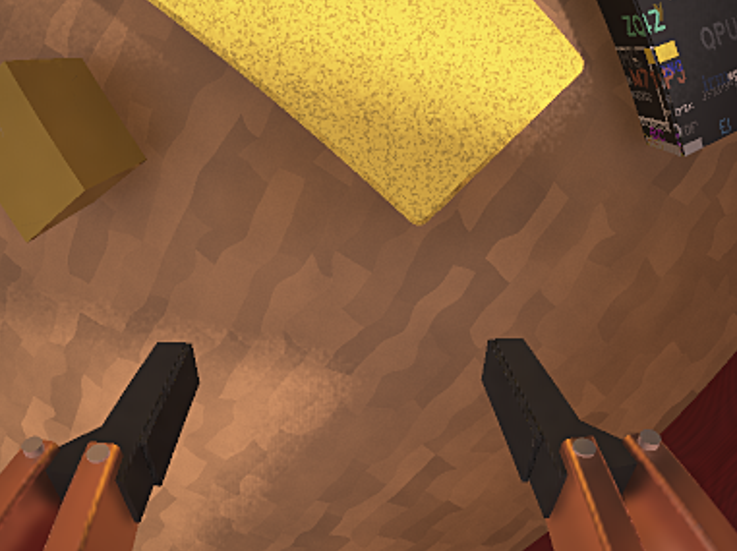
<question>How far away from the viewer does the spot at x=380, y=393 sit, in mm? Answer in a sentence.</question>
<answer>That's 199 mm.</answer>
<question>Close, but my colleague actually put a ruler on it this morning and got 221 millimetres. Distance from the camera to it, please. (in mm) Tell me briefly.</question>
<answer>221 mm from the camera.</answer>
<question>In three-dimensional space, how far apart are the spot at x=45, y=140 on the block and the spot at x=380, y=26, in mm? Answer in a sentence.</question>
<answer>I get 105 mm.</answer>
